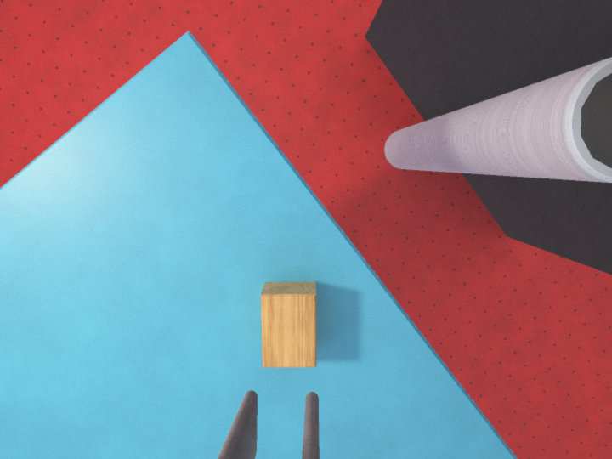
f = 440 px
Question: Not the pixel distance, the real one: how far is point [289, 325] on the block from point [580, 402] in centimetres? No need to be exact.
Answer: 112 cm

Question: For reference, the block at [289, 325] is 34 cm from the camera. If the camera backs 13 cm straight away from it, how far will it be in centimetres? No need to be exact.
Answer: 47 cm

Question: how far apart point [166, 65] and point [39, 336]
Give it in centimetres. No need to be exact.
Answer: 25 cm

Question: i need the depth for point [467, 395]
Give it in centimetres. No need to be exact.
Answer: 39 cm

